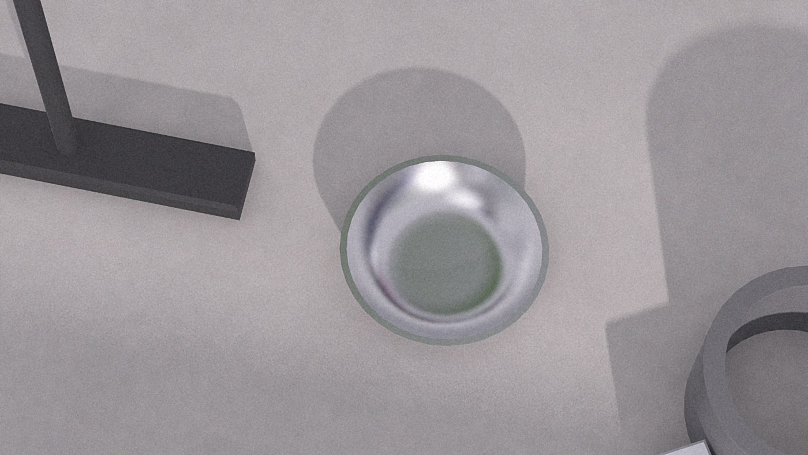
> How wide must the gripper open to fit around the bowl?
roughly 89 mm
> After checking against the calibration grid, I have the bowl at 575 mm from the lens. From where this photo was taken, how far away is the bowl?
575 mm
